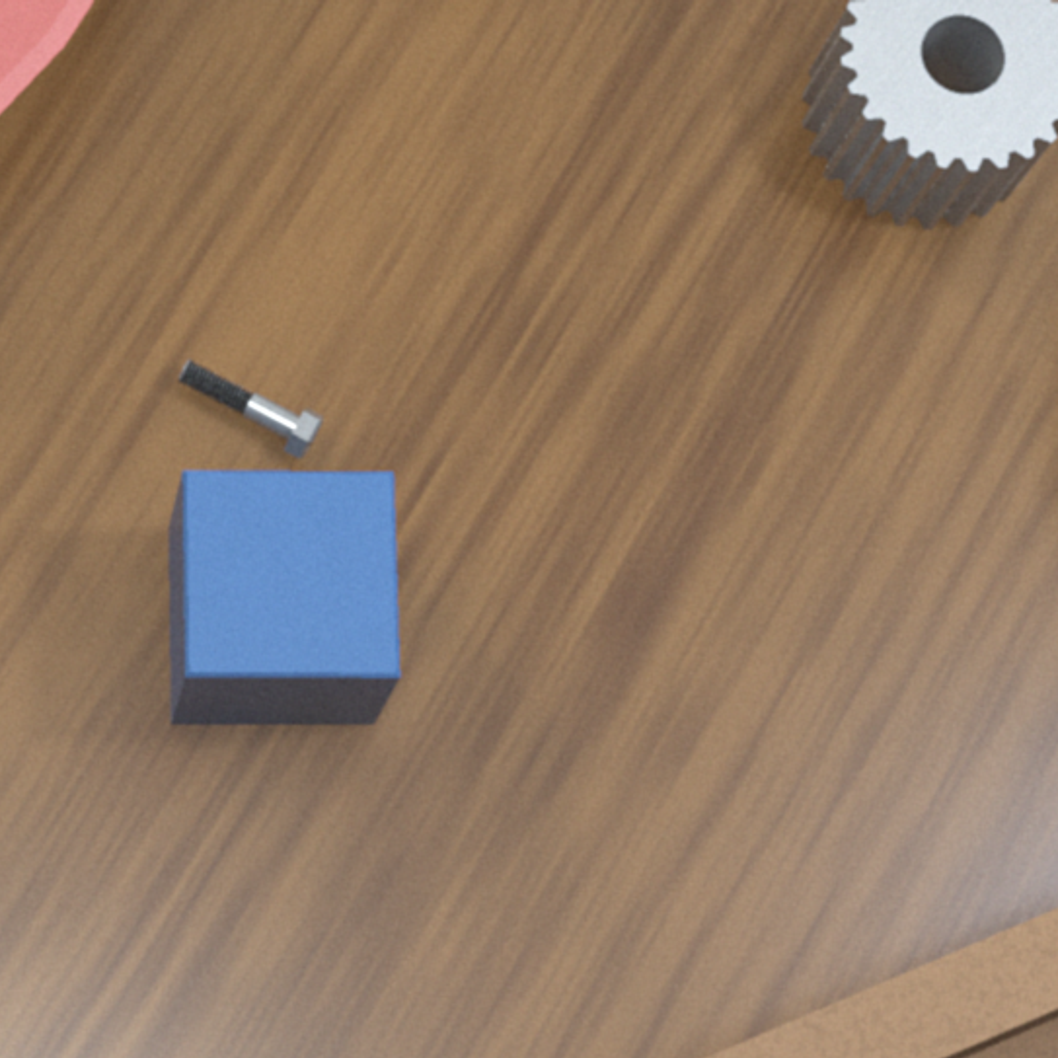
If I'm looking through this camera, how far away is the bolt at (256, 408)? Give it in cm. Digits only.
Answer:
50
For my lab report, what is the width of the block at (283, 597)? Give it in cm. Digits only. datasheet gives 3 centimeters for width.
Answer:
3
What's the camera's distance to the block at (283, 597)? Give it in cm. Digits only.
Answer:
47
